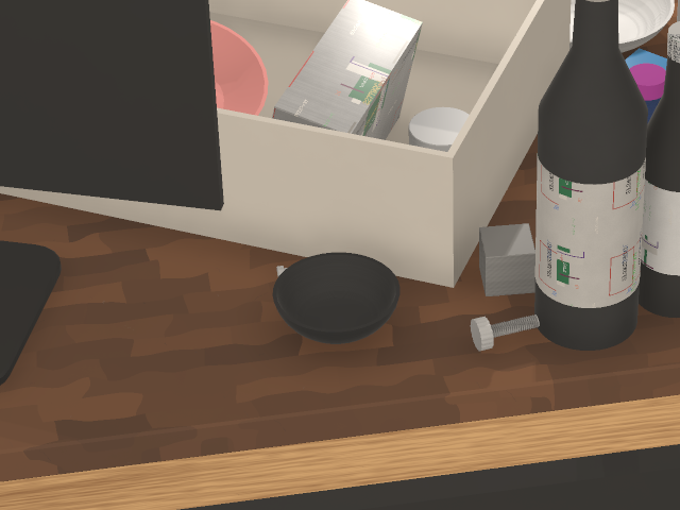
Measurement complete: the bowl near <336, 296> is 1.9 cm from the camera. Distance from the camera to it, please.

1.9 cm can't be right. It looks like about 1.91 meters.

